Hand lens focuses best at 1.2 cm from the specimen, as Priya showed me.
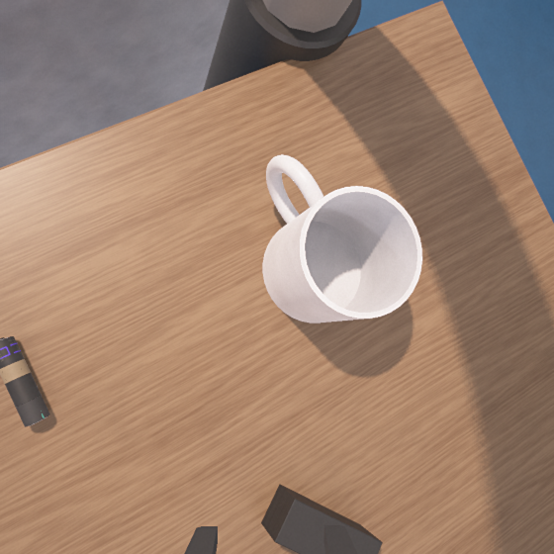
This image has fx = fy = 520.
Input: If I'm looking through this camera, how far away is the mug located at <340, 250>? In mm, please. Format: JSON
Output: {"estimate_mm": 361}
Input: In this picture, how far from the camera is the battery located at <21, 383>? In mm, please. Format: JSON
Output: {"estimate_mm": 288}
